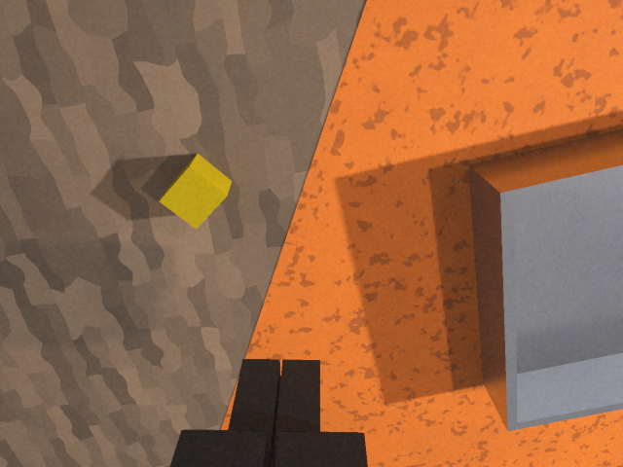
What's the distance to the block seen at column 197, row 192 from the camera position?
Roughly 0.189 metres.
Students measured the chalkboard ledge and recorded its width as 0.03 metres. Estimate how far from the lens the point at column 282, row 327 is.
I'd estimate 0.248 metres.
